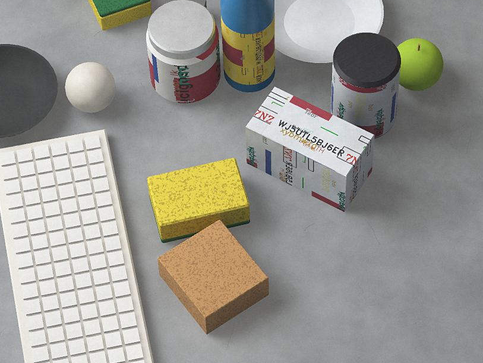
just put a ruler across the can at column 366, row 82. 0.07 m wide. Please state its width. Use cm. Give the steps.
Real span = 7.0 cm (as stated)
So the width is 7.0 cm.
